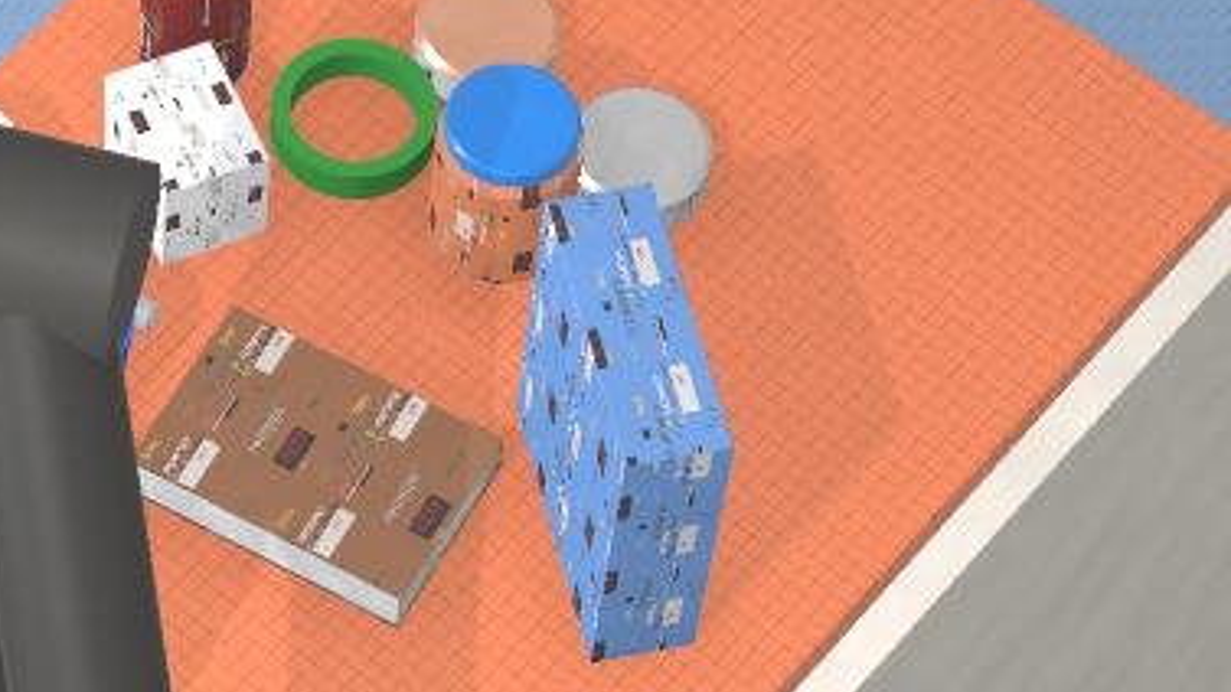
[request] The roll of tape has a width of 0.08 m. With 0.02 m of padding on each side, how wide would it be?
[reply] That comes to 0.12 m.
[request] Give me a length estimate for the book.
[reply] 0.15 m end to end.
